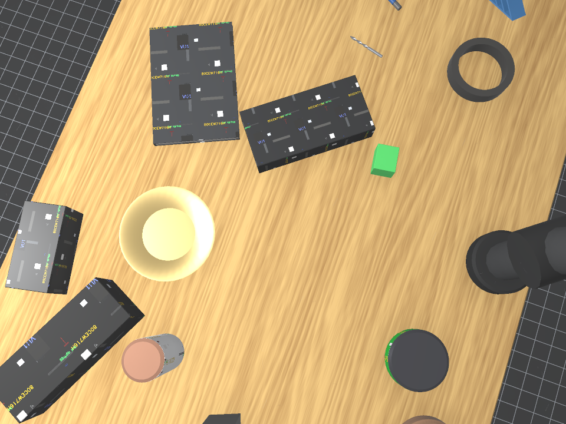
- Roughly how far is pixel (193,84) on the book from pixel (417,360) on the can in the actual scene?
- 53.2 centimetres
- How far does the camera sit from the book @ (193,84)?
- 84.9 centimetres
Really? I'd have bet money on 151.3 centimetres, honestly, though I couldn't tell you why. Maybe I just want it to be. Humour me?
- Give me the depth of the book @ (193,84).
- 84.9 centimetres
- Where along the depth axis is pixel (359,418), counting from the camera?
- 76.8 centimetres
